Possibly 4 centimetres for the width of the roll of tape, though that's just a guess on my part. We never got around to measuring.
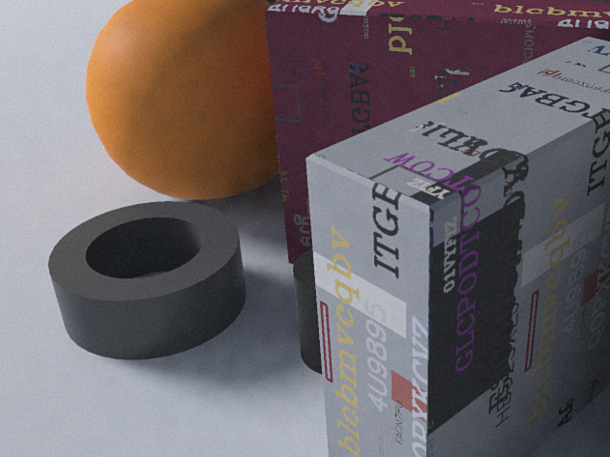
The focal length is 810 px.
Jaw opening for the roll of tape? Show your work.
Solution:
Distance ≈ 21.7 cm
Edges: (56, 296), (242, 265)
Size in the image = sqrt((242 - 56)^2 + (296 - 265)^2) = 189 px
Actual size = distance * size in the image / focal length = 21.7 * 189 / 810 = 5.1 cm
